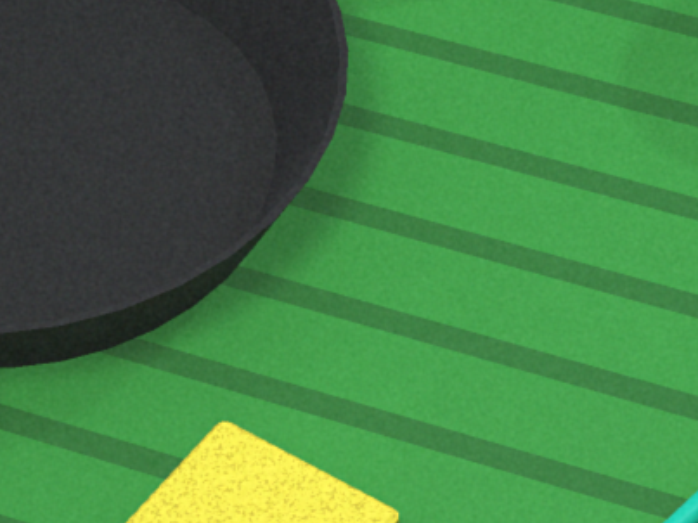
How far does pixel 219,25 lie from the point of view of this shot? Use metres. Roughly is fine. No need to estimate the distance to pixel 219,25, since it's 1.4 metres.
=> 1.4 metres
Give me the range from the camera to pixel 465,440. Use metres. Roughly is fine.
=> around 1.3 metres
